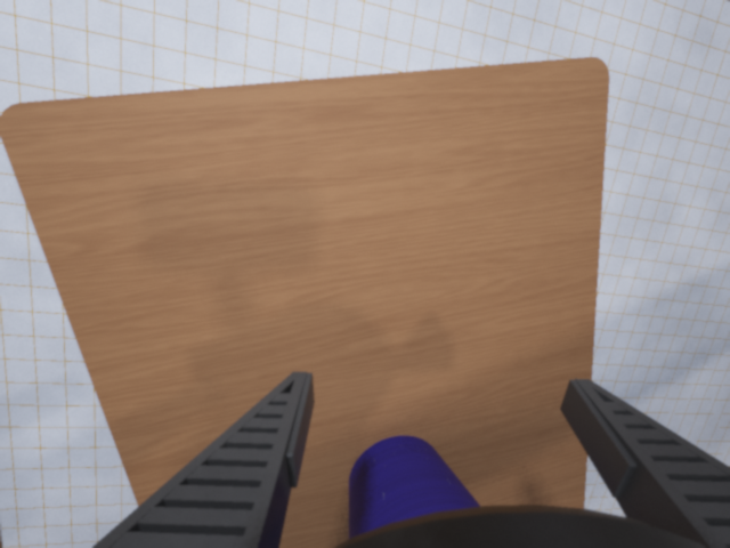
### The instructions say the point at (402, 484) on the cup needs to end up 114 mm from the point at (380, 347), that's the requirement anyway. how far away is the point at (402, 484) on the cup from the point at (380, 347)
69 mm

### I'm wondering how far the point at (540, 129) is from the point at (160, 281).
209 mm

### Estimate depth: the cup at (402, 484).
178 mm

